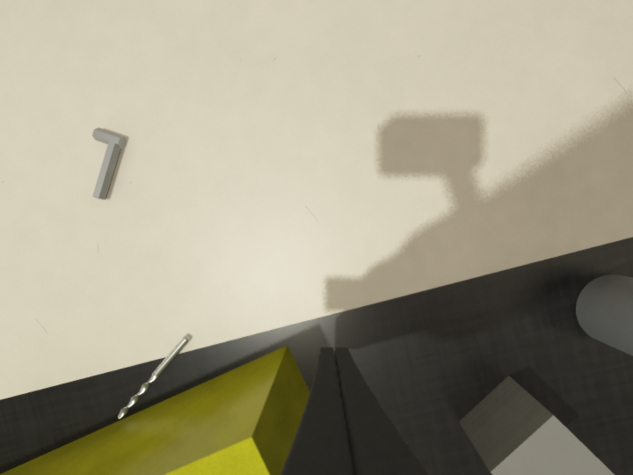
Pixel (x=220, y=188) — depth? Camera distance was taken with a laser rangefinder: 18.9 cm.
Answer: 18.9 cm
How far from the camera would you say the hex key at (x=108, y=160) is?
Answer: 18.5 cm
